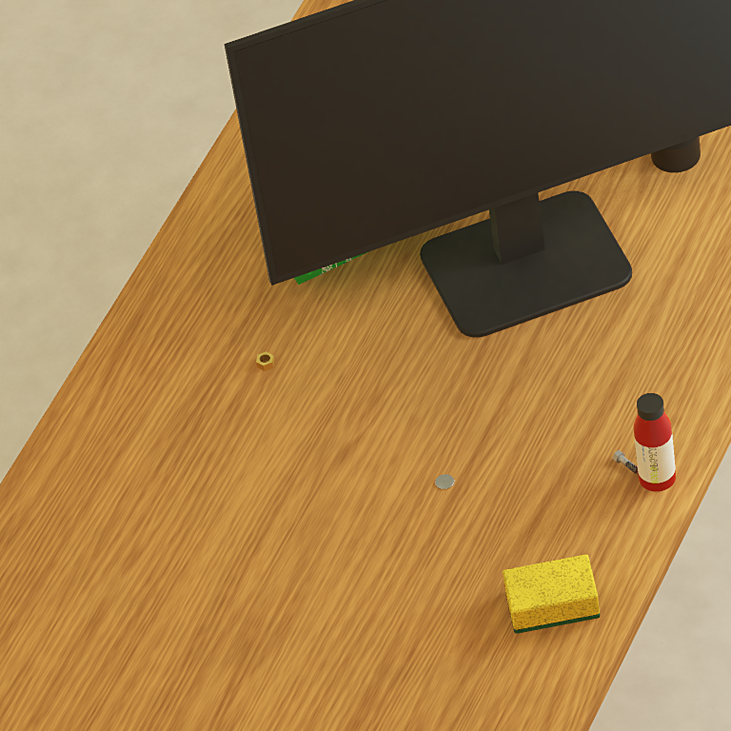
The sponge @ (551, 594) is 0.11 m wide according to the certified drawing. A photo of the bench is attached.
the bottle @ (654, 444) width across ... 0.05 m
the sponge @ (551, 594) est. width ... 0.11 m
